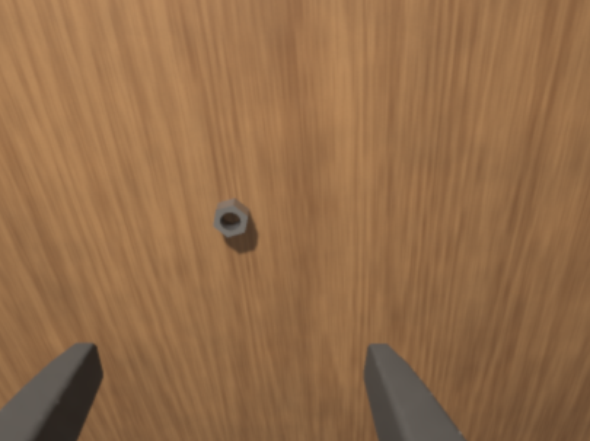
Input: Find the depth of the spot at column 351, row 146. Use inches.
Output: 8.6 inches.
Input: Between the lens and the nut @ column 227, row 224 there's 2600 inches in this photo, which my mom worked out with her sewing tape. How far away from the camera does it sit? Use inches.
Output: Roughly 9.3 inches. The 2600 inches figure must have the wrong number or unit.
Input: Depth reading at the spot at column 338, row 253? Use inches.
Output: 10 inches.
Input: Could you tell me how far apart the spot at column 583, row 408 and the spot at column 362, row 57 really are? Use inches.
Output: 13.3 inches.
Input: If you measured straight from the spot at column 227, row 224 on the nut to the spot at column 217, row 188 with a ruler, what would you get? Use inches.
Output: 0.9 inches.
